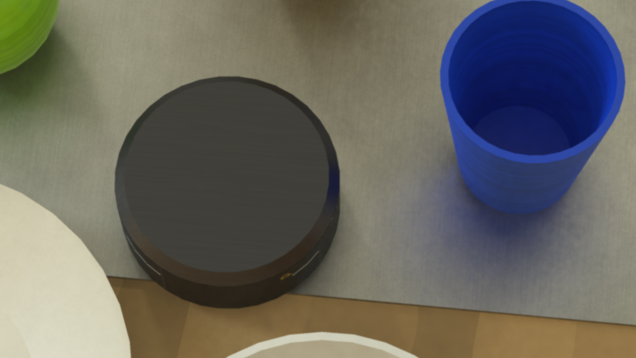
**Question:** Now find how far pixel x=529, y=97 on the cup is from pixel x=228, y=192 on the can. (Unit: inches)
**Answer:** 5 in

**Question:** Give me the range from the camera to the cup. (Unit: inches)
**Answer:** 36.4 in

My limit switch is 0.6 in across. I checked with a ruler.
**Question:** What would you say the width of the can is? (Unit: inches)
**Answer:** 3.3 in

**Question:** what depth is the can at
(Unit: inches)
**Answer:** 34.8 in

